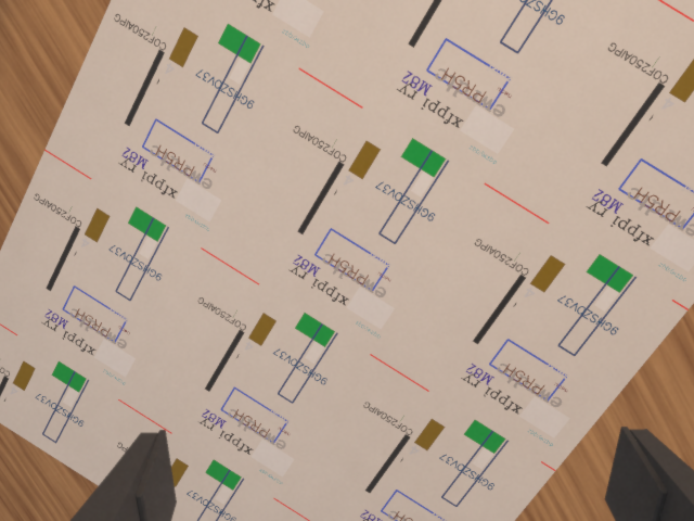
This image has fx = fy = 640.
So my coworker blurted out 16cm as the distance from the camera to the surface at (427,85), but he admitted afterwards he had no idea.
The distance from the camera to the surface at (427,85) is 20cm.
